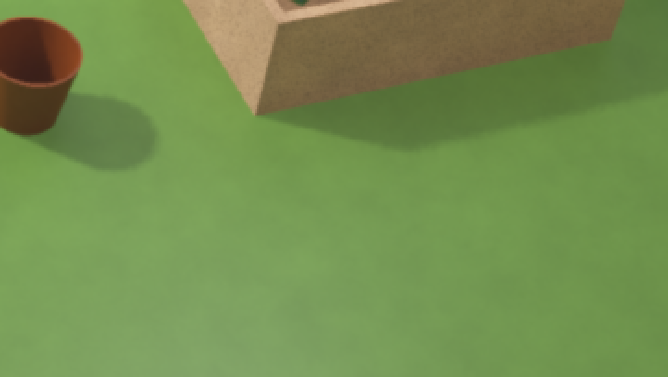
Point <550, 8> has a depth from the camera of 2.7 m.
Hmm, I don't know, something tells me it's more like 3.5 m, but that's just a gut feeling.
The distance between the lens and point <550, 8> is 2.7 m.
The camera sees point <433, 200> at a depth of 2.6 m.
